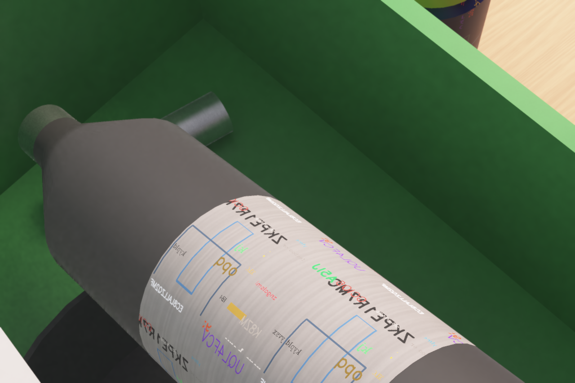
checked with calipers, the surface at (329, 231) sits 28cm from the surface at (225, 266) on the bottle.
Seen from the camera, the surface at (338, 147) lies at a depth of 87cm.
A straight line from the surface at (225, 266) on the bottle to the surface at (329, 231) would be 28cm long.
